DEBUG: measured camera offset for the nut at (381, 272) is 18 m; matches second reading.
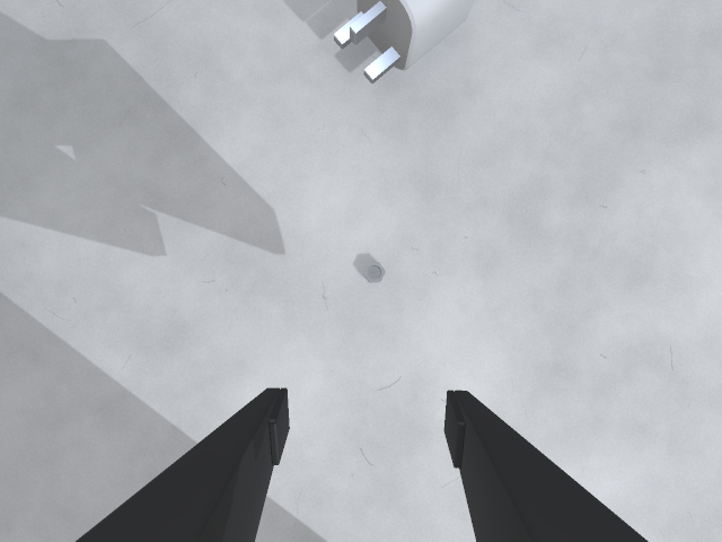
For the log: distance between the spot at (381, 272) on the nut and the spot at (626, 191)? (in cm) About 13.1 cm
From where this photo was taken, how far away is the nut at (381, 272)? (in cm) About 18.4 cm, going by the photo. Is 18 m a typo?
